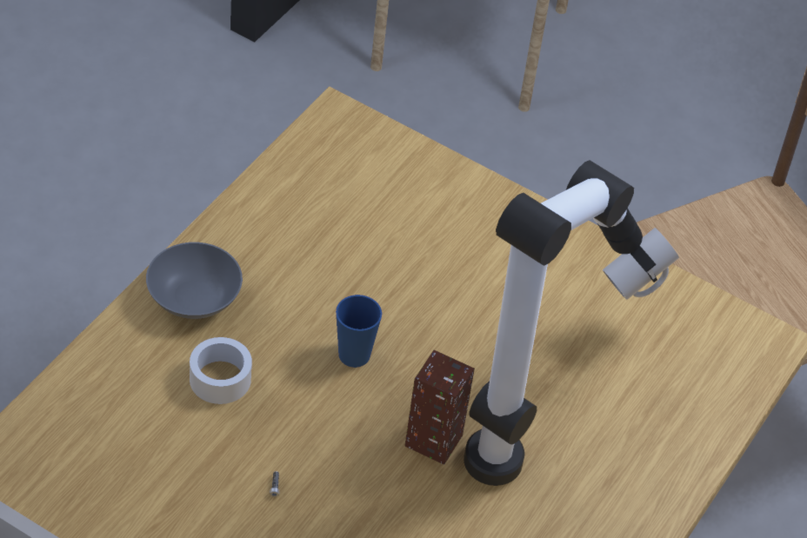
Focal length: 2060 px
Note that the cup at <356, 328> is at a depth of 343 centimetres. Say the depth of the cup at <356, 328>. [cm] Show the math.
Depth = 343.0 cm, as given
So the depth is 343.0 cm.
